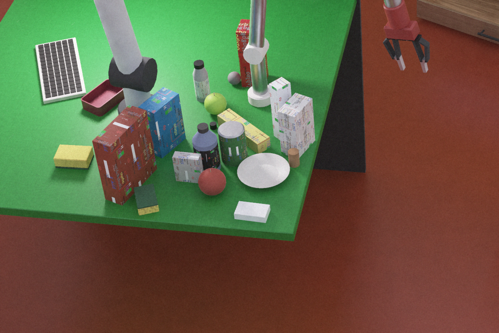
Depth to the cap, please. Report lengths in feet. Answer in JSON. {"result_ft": 11}
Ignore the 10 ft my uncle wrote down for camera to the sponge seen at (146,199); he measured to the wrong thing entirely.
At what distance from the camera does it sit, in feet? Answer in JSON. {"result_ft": 11}
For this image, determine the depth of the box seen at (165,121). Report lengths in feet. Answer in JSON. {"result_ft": 11}
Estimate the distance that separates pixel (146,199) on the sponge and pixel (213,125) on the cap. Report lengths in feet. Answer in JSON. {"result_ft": 1}
